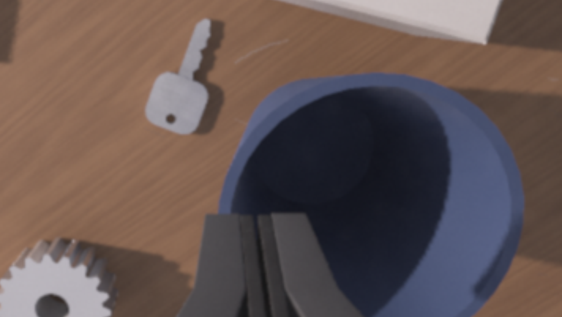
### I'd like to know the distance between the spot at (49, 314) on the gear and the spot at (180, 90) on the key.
10.4cm

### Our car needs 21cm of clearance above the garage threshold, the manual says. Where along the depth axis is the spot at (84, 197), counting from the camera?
Maybe 22cm.

